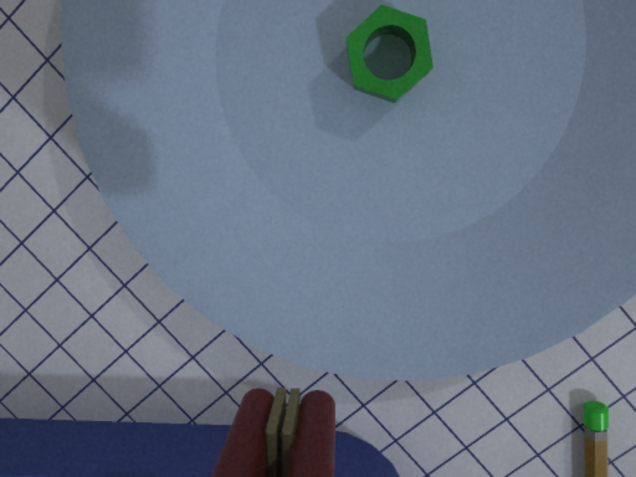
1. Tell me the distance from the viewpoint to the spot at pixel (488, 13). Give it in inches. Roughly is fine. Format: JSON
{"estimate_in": 6}
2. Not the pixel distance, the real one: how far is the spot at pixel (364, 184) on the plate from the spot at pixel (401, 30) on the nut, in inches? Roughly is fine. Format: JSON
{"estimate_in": 2}
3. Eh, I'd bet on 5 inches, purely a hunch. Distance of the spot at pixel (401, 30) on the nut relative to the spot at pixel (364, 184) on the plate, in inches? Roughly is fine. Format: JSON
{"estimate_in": 2}
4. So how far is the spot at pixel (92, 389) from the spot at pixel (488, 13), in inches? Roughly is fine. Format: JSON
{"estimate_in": 8}
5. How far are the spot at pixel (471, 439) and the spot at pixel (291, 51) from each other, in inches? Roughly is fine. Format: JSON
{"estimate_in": 6}
